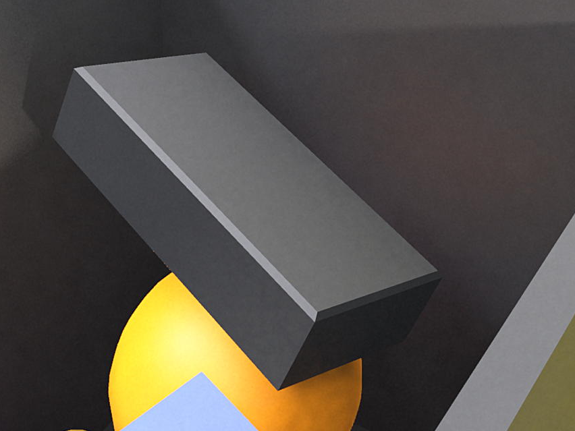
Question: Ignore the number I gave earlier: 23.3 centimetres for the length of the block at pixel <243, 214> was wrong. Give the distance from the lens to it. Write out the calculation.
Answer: True span ≈ 11.3 cm
Edges: (78, 67), (378, 350)
Span in the image = √((378 - 78)² + (350 - 67)²) = 412 px
Focal length ≈ 1170 px
Depth = focal length · true span / span in the image = 1170 · 11.3 / 412 = 32.1 cm
